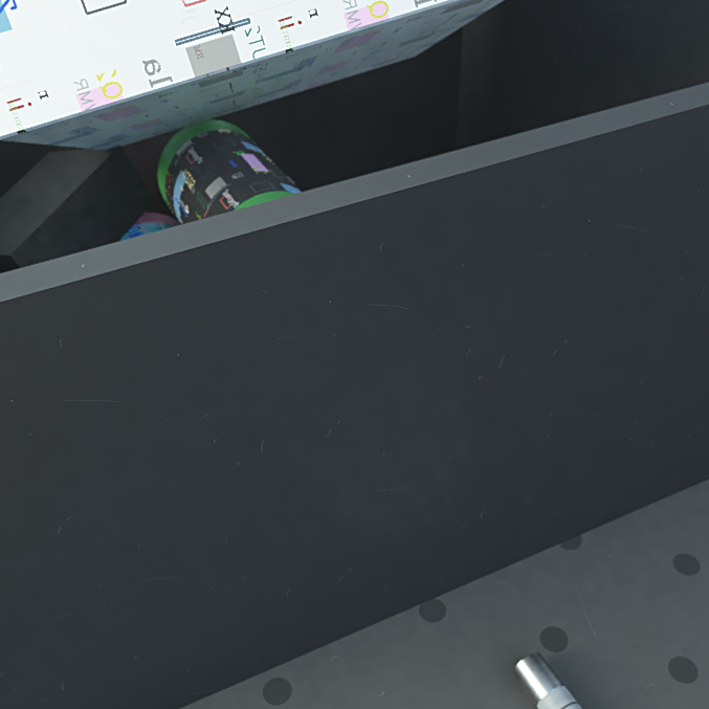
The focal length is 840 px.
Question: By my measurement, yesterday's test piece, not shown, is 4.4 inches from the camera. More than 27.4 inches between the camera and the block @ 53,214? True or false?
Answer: False

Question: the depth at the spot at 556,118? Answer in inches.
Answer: Around 18.8 inches

